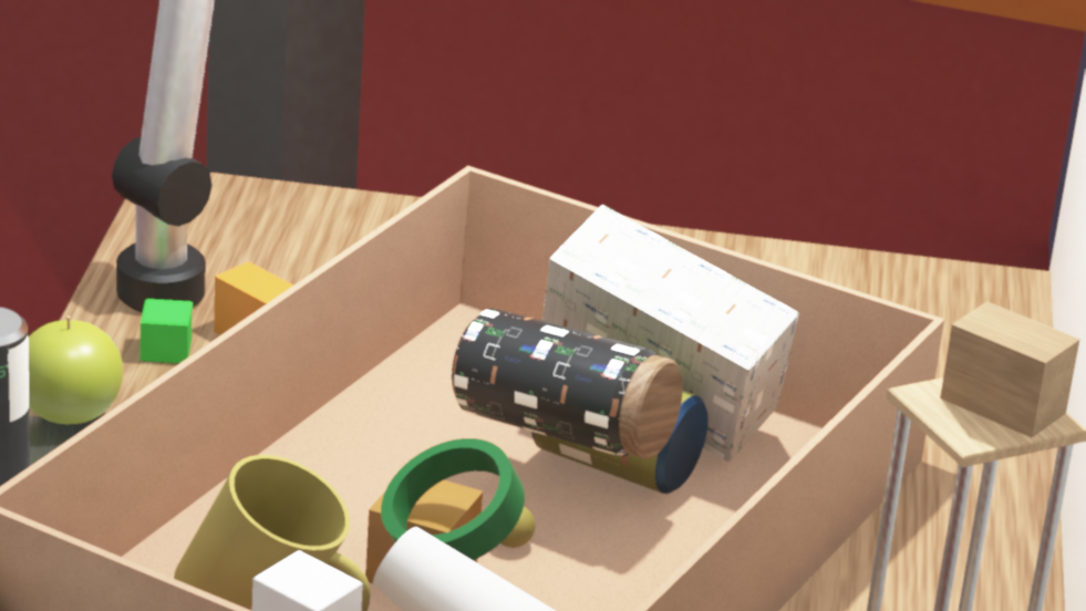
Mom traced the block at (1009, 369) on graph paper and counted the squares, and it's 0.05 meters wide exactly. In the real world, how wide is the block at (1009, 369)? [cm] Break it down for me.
True size = 5.0 cm (as stated)
So the width is 5.0 cm.
